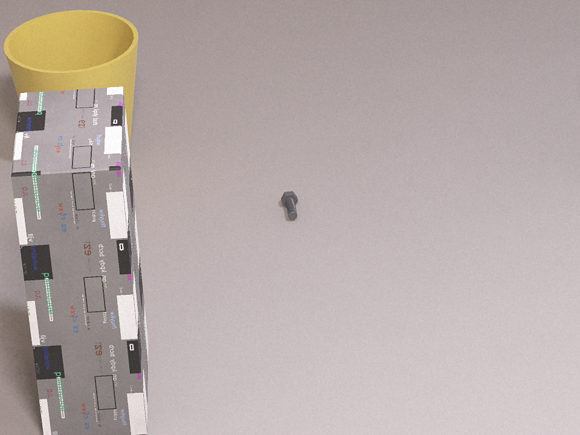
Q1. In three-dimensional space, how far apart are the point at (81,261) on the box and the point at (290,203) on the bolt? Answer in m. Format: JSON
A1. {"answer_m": 0.28}

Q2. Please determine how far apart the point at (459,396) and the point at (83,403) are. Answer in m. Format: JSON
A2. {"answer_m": 0.22}

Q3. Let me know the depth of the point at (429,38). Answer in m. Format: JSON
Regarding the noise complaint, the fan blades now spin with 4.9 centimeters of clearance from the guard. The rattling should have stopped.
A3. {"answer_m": 1.88}

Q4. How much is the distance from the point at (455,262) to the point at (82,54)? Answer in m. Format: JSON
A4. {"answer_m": 0.31}

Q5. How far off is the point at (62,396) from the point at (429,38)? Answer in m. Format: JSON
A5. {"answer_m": 0.52}

